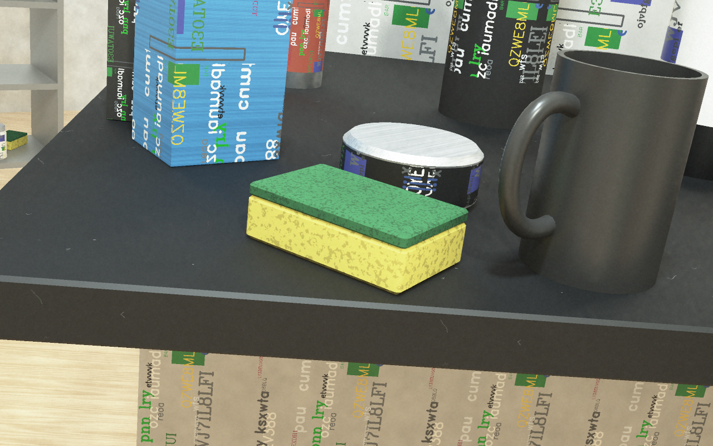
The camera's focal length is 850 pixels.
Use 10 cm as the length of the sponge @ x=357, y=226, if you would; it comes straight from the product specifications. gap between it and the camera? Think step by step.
True size ≈ 10.0 cm (as stated)
Opposite edges: (251, 195), (459, 260)
Apparent size = sqrt((459 - 251)^2 + (260 - 195)^2) = 218 px
Distance from the camera = focal length * true size / apparent size = 850 * 10.0 / 218 = 39.0 cm
